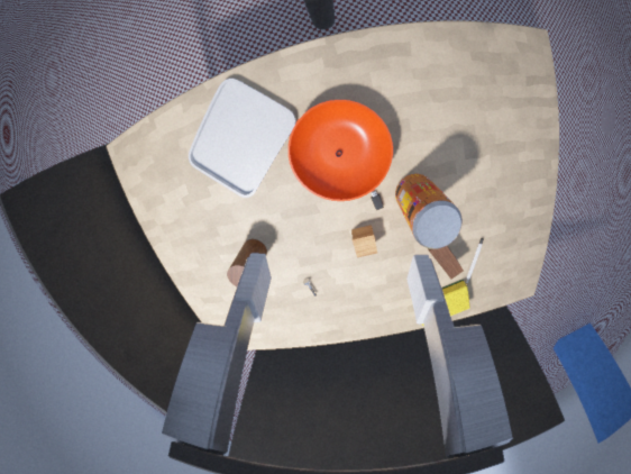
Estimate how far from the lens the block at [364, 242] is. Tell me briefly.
The range from the camera to the block at [364, 242] is 39.7 centimetres.

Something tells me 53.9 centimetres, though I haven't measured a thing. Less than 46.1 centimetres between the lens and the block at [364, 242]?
yes

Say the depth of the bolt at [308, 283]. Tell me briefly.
The range from the camera to the bolt at [308, 283] is 47.8 centimetres.

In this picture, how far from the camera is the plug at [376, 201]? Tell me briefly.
The camera is separated from the plug at [376, 201] by 39 centimetres.

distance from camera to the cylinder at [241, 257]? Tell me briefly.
The cylinder at [241, 257] has a depth from the camera of 40.3 centimetres.

